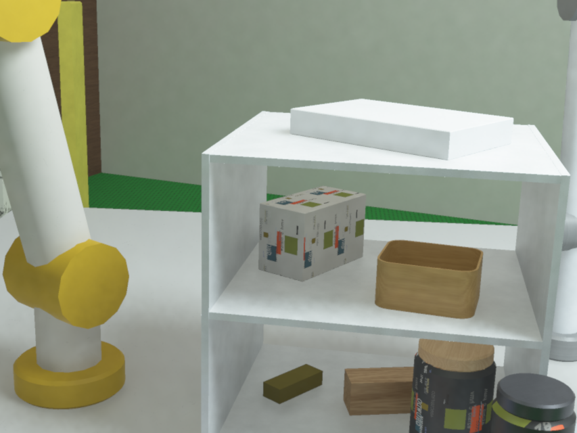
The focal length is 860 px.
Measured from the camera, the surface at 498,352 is 1164mm away.
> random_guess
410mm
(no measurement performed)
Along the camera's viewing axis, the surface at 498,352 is 1164mm out.
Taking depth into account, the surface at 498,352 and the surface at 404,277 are 387mm apart.
